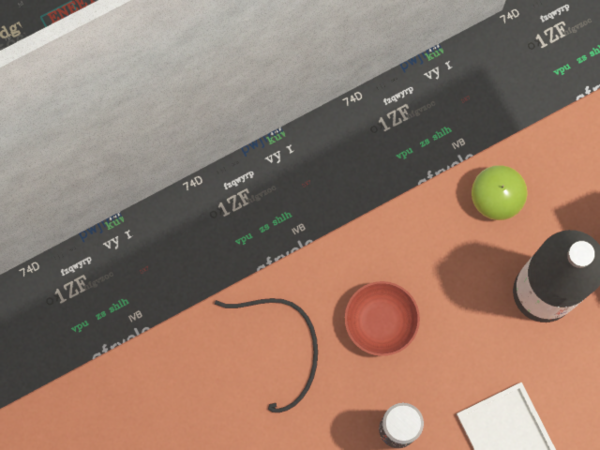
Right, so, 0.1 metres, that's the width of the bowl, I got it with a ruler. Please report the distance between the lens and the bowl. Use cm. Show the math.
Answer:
Real span = 10.0 cm, as given
Endpoints: (345, 318), (419, 318)
Span in pixels = 419 - 345 = 74 px
Focal length ≈ 1540 px
Depth = focal length · real span / span in pixels = 1540 · 10.0 / 74 = 208.1 cm
